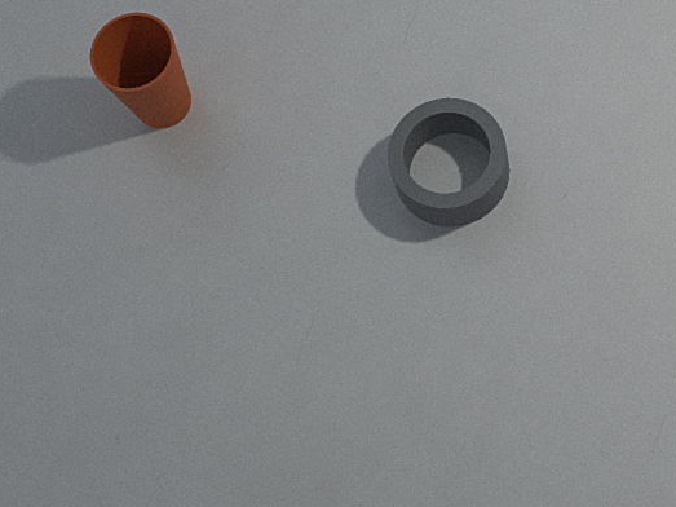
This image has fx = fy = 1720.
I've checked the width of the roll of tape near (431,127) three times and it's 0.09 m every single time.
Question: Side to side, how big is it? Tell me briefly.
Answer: 0.09 m wide.

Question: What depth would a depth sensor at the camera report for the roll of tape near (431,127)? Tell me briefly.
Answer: It's 1.36 m away.

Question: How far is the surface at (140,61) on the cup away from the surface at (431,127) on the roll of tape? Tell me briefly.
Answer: 0.24 m

